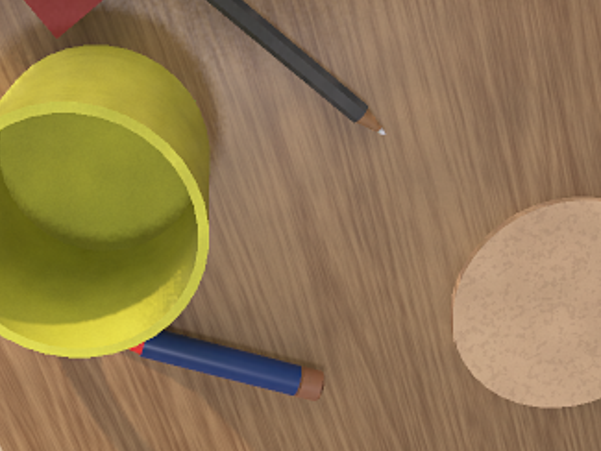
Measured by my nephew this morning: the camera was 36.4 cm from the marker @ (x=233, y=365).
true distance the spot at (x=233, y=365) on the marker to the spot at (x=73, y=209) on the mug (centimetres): 8.3
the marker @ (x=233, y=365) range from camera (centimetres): 36.4
